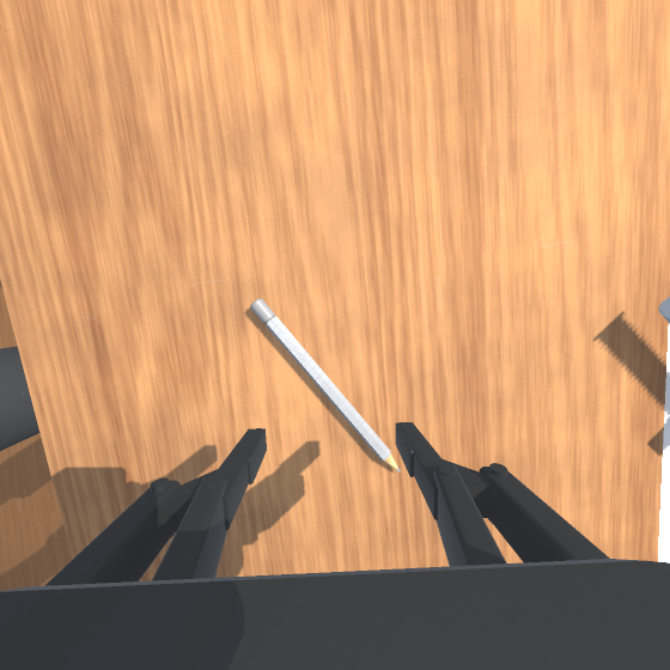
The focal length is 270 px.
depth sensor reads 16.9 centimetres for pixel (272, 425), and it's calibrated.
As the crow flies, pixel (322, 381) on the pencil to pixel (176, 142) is 15.2 centimetres.
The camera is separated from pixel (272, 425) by 16.9 centimetres.
